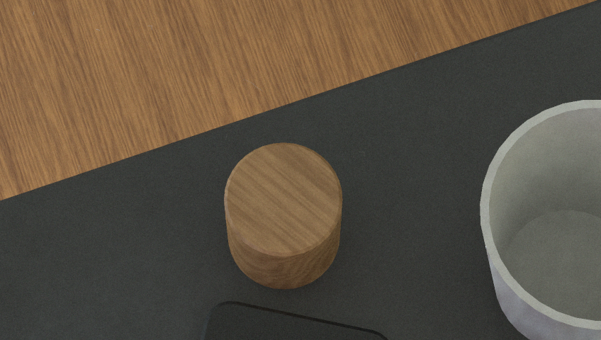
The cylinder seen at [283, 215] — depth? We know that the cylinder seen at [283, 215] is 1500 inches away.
About 31.8 inches, going by the photo. Is 1500 inches a typo?

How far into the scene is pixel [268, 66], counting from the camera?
That's 70.4 inches.

